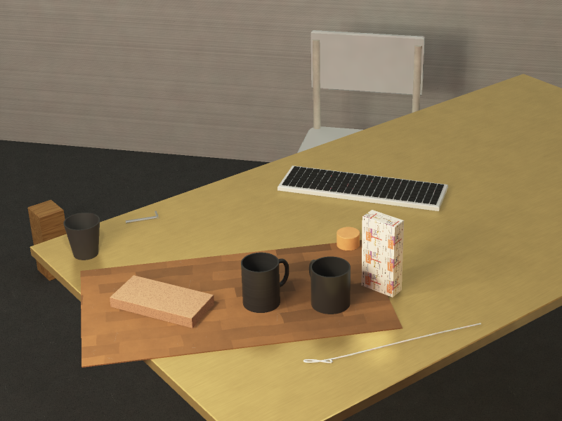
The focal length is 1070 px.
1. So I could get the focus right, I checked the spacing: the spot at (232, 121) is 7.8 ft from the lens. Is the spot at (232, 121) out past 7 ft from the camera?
Yes.
